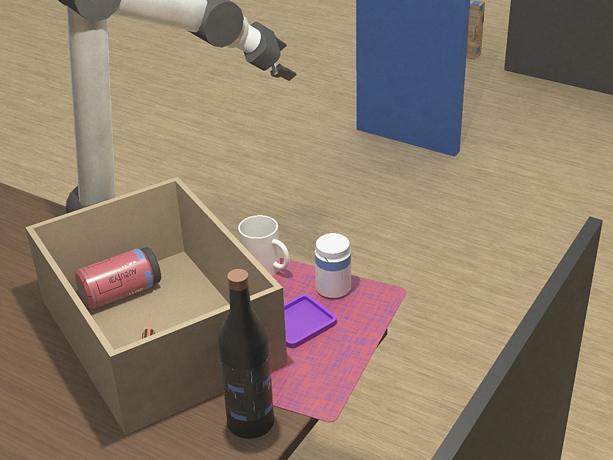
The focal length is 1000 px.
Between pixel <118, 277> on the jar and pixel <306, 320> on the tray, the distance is 35cm.
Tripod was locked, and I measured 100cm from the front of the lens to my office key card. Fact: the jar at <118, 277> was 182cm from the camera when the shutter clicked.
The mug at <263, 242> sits 186cm from the camera.
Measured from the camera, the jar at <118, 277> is 182cm away.
